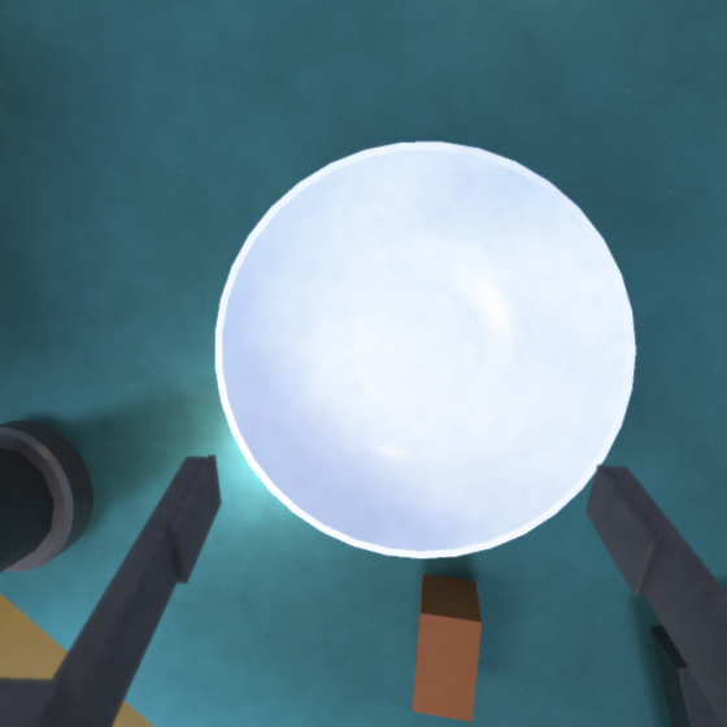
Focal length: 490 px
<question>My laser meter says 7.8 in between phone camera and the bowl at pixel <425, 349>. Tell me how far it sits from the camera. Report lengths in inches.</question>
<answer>The z-distance from the camera to the bowl at pixel <425, 349> is 7.8 in.</answer>
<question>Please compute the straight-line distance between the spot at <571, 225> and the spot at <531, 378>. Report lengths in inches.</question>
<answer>Straight-line distance, the spot at <571, 225> to the spot at <531, 378>: 2.4 in.</answer>
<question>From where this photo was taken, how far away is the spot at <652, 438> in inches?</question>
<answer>The distance from the camera to the spot at <652, 438> is 7.6 in.</answer>
